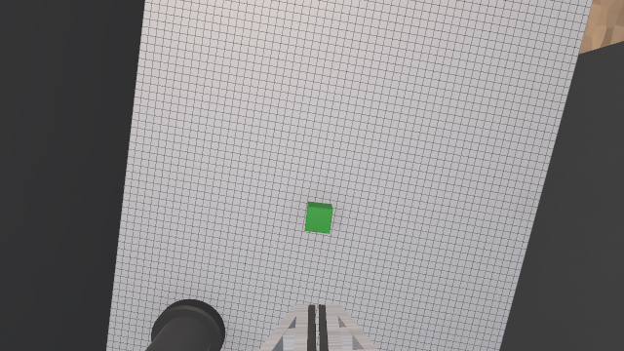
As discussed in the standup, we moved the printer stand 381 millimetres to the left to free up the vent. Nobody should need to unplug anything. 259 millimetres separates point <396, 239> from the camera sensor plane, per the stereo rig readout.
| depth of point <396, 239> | 259 millimetres |
